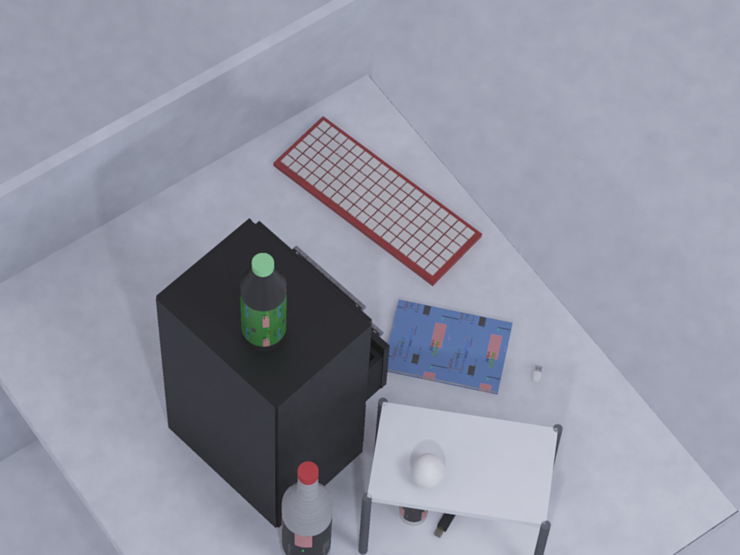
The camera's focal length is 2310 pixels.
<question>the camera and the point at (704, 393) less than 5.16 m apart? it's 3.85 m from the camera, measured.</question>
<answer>Yes.</answer>
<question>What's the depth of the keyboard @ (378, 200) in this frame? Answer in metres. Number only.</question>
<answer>3.38</answer>
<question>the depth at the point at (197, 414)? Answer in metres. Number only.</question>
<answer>3.07</answer>
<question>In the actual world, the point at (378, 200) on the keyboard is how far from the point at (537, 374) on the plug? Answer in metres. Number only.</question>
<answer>0.36</answer>
